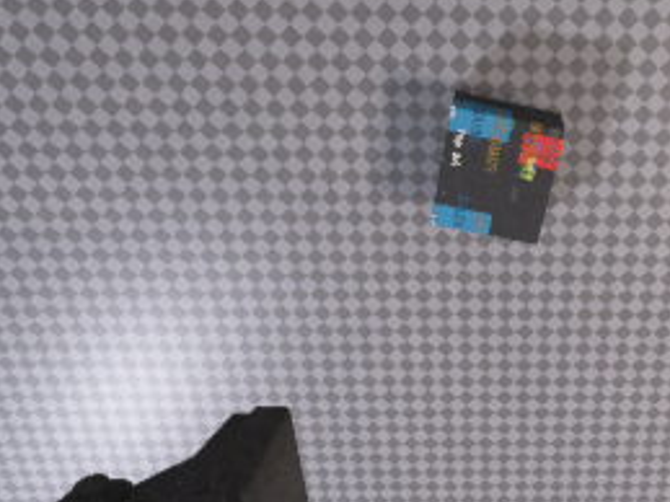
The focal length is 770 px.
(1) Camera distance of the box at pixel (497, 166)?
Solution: Approx. 37.1 centimeters.
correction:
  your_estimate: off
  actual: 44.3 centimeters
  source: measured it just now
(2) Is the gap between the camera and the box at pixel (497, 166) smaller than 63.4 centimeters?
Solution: Yep.
